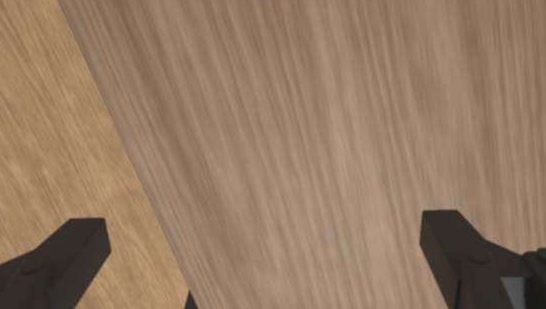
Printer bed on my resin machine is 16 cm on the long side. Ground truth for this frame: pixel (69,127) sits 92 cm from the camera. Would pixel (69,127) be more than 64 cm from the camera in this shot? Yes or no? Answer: yes
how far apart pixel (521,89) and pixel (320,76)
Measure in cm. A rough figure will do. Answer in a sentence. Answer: In the real scene, pixel (521,89) and pixel (320,76) are separated by 14 cm, point to point.
